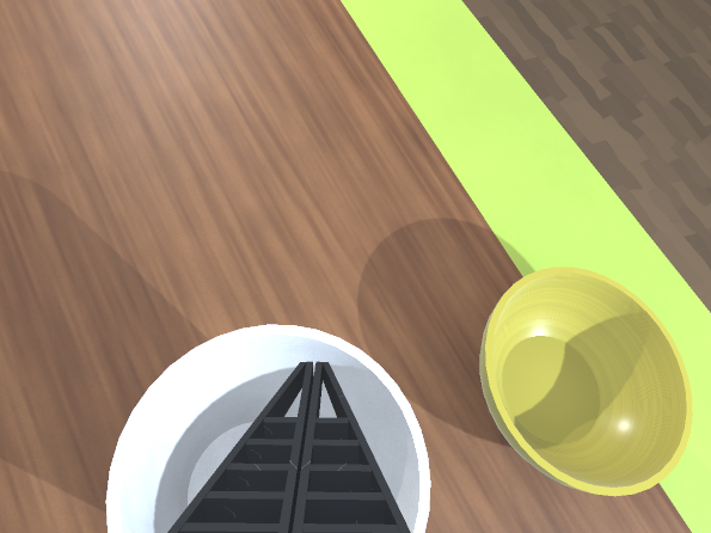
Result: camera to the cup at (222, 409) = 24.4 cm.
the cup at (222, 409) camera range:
24.4 cm
